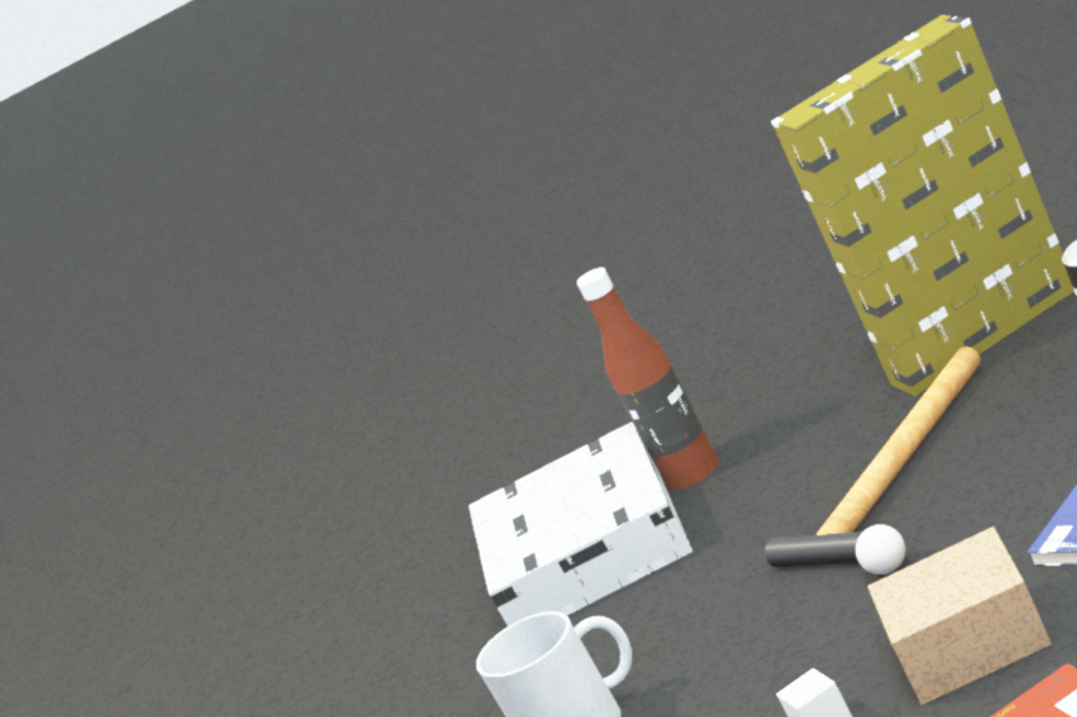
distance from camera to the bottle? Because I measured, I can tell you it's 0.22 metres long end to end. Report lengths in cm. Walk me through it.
Physical span ≈ 22.0 cm (from the question)
Endpoints: (588, 272), (697, 482)
Span in pixels = sqrt((697 - 588)^2 + (482 - 272)^2) = 237 px
Focal length ≈ 2340 px
Distance = focal length * physical span / span in pixels = 2340 * 22.0 / 237 = 217.2 cm
